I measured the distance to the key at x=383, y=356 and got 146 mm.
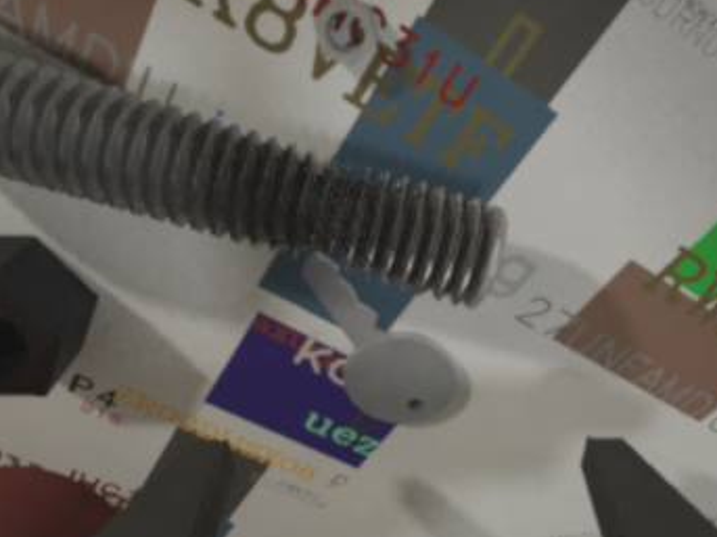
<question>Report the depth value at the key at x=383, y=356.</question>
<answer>That's given as 146 mm.</answer>
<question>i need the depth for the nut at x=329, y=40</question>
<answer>It's 109 mm away.</answer>
